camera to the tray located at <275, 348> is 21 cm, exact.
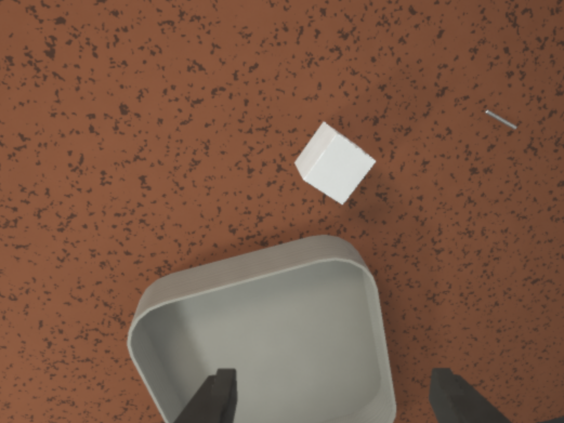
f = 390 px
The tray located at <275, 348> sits 21 cm from the camera.
